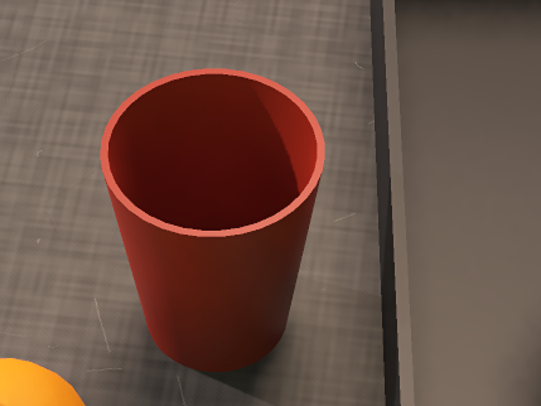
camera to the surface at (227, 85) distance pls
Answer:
75.7 cm.
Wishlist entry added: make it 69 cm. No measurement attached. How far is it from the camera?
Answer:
75.7 cm.
